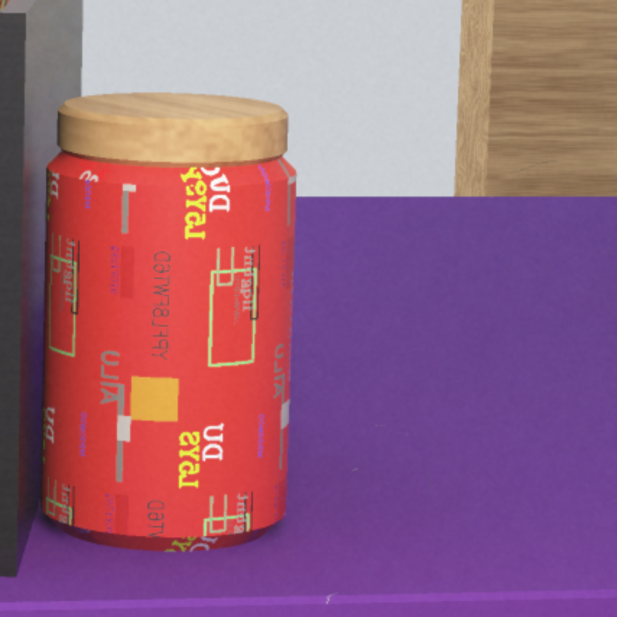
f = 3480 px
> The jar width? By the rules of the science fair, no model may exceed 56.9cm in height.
7.7cm
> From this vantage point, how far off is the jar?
106.5cm
